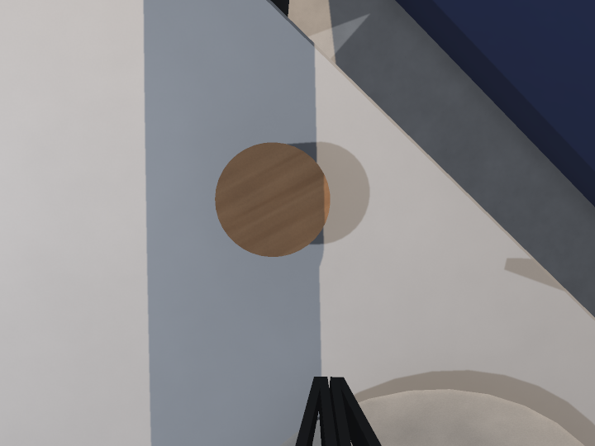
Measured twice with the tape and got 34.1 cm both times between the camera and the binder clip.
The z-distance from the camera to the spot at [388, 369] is 24.4 cm.
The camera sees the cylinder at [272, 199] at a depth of 19.5 cm.
